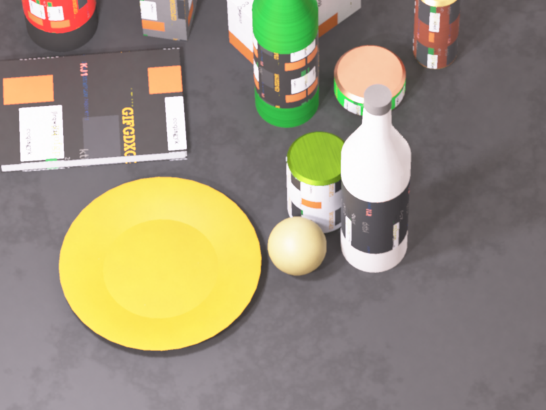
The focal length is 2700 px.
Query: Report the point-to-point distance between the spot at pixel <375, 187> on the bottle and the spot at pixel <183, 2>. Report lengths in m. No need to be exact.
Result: 0.4 m
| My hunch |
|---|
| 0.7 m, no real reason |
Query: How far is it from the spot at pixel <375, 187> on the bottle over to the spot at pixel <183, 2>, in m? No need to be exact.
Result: 0.4 m
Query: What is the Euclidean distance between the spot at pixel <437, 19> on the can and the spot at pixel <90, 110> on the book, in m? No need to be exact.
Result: 0.4 m
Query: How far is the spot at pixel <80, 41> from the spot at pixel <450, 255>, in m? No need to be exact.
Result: 0.5 m
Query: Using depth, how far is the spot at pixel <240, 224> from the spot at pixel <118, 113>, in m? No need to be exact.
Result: 0.2 m
